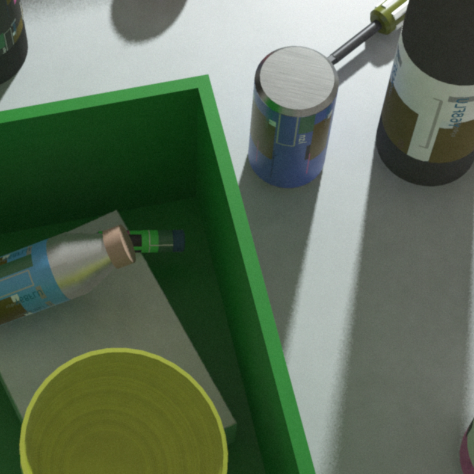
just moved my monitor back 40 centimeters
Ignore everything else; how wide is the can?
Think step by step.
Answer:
Depth ~ 105.6 cm
Edges: (251, 110), (331, 123)
Size in pixels = sqrt((331 - 251)**2 + (123 - 110)**2) = 81 px
Focal length ~ 1330 px
Physical size = depth * size in pixels / focal length = 105.6 * 81 / 1330 = 6.4 cm
